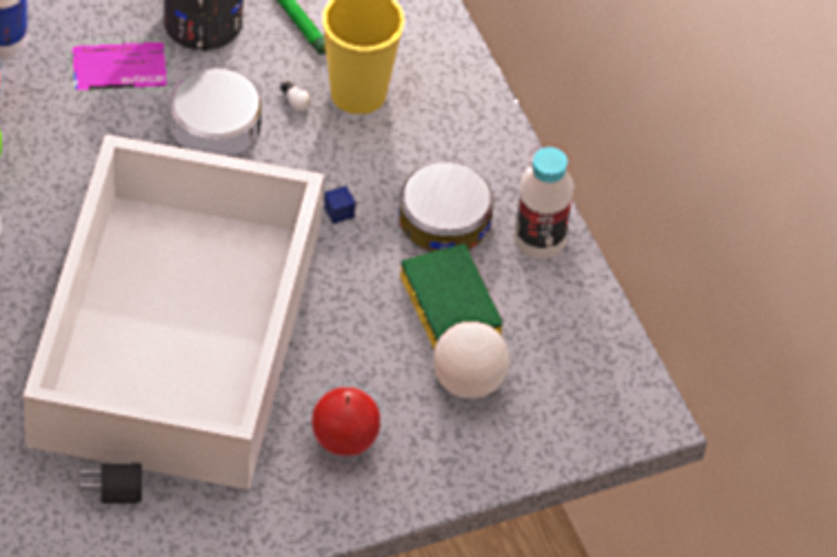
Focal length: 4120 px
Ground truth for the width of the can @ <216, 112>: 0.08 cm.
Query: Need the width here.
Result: That 0.08 cm doesn't fit this picture. I'd estimate 0.08 m.
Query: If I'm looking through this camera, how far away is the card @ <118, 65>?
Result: ~3.85 m
